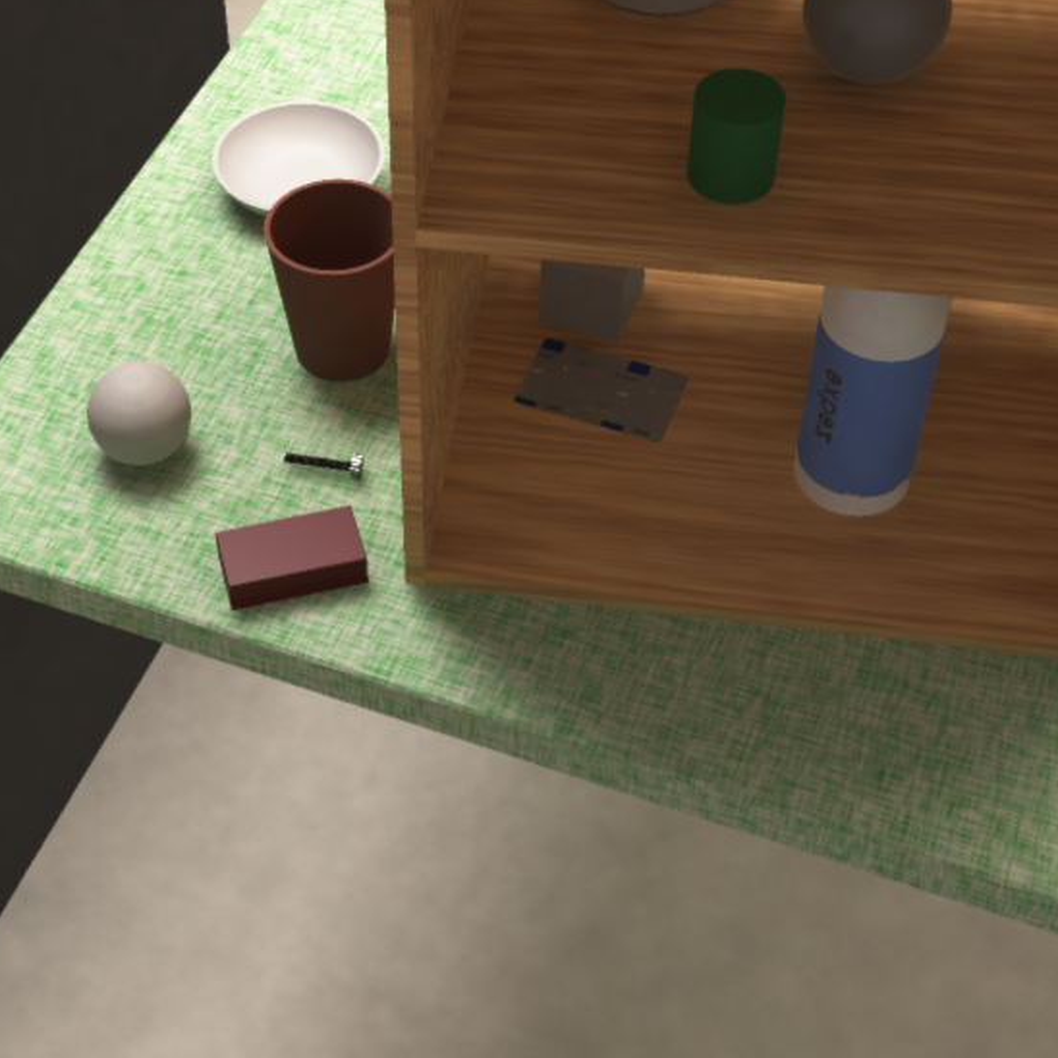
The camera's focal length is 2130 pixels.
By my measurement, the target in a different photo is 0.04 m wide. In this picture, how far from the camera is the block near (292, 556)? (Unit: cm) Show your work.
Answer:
Real span ≈ 4.3 cm
Edge pixels: (284, 518), (300, 595)
Span in pixels = √((300 − 284)² + (595 − 518)²) = 79 px
Distance = focal length × real span ÷ span in pixels = 2130 × 4.3 ÷ 79 = 115.9 cm
